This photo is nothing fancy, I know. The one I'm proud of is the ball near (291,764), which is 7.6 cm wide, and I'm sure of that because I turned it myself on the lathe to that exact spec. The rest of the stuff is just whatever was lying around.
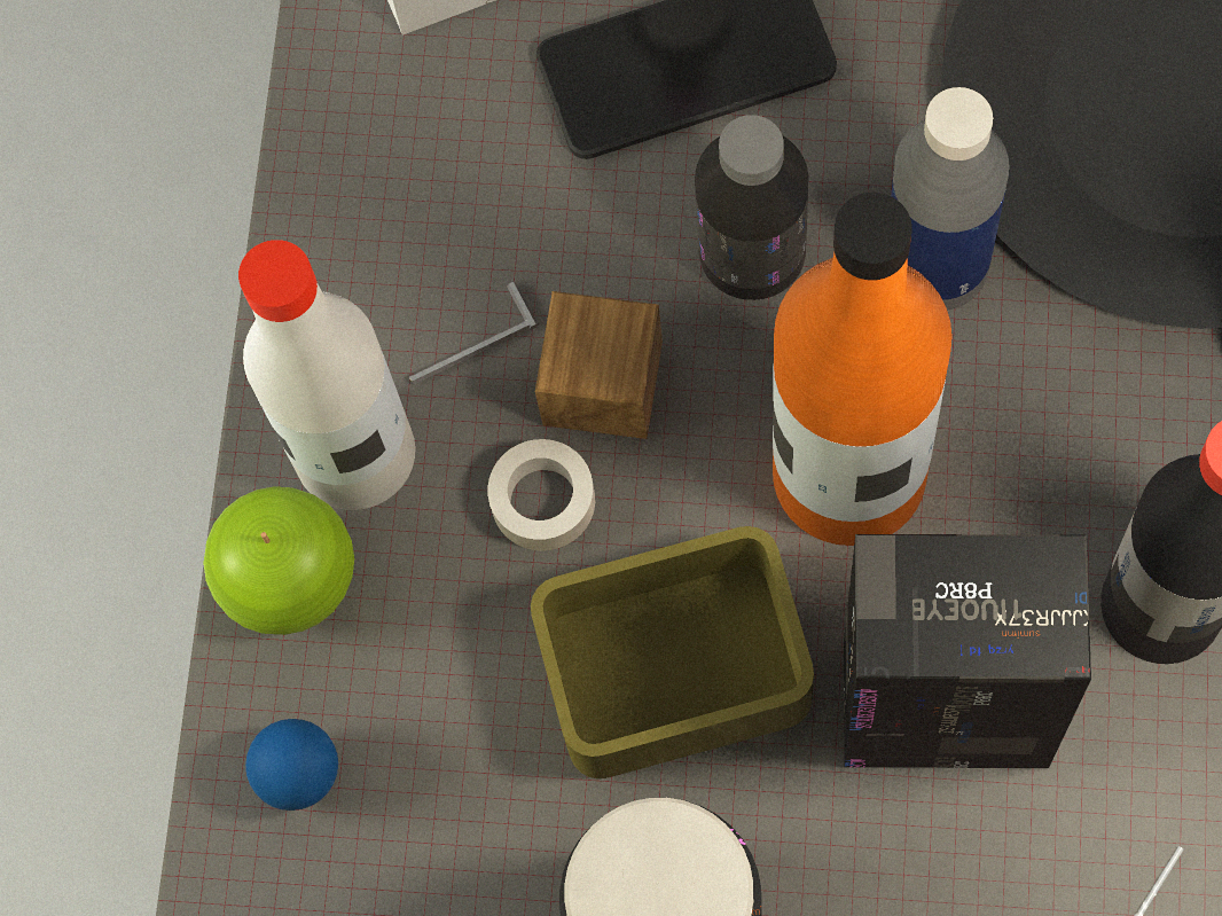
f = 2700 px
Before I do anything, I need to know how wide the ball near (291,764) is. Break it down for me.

Real size = 7.6 cm, as given
So the width is 7.6 cm.
